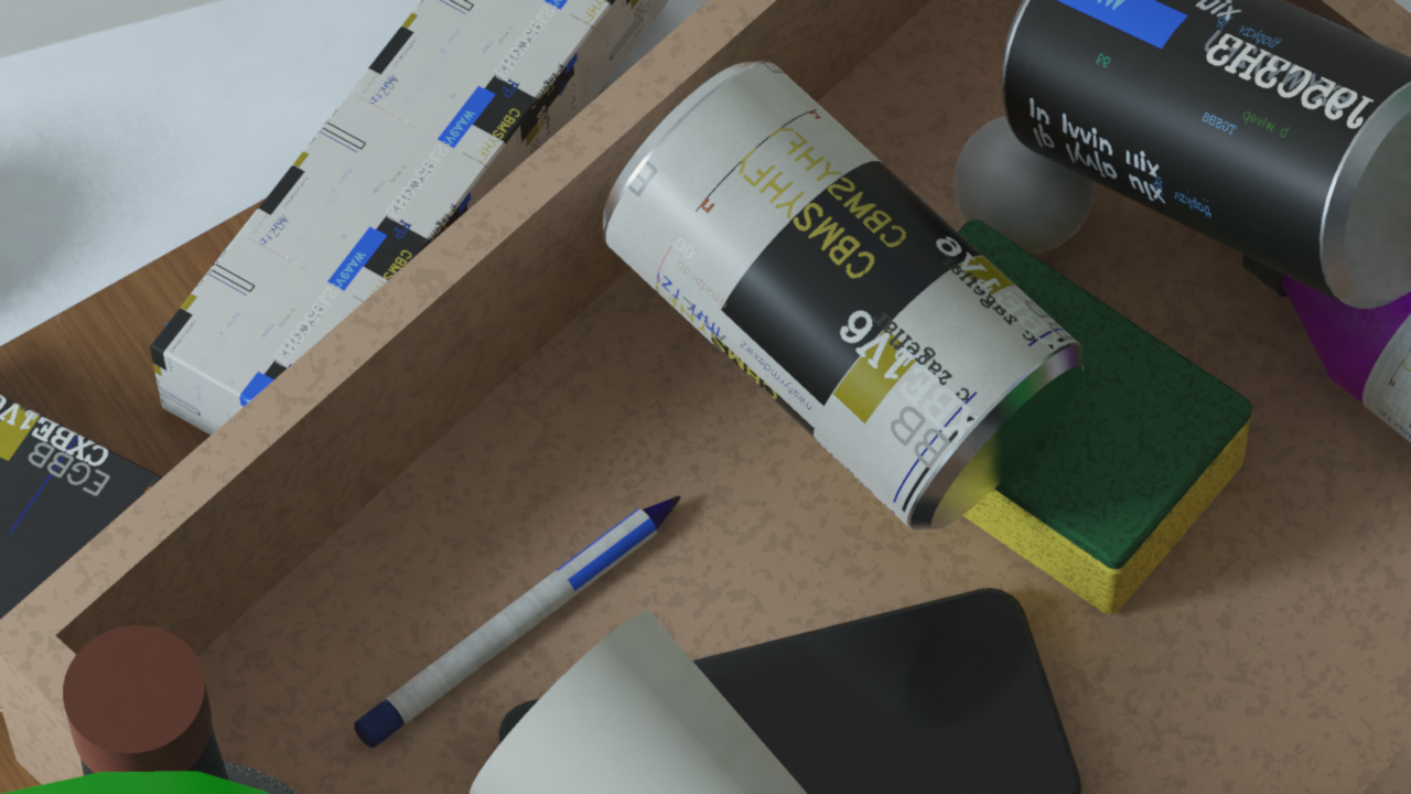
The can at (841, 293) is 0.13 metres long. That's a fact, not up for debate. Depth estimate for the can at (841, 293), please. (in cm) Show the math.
Real span ≈ 13.0 cm (as stated)
Opposite edges: (660, 123), (1021, 460)
Span in the image = √((1021 − 660)² + (460 − 123)²) = 494 px
Focal length ≈ 5460 px
Distance = focal length × real span / span in the image = 5460 × 13.0 / 494 = 143.7 cm
